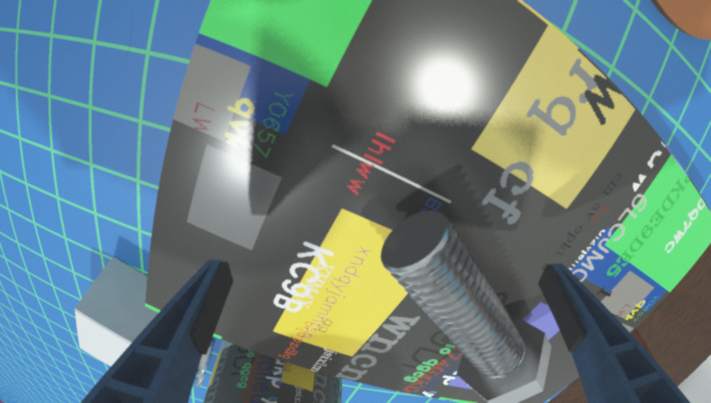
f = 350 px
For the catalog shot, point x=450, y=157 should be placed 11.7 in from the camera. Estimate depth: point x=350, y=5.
2.7 in
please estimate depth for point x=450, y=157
3.5 in
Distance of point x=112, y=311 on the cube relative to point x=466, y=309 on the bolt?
5.8 in
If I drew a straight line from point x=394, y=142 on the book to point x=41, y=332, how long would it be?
13 in
